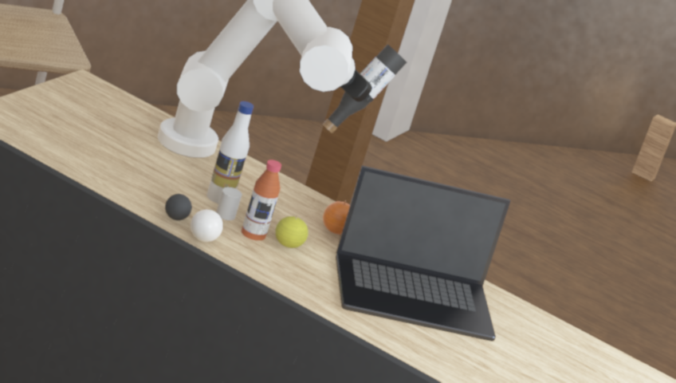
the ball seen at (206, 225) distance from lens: 3.89 m
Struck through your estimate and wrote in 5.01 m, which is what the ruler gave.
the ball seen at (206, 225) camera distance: 5.01 m
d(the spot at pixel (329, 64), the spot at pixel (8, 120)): 0.96 m
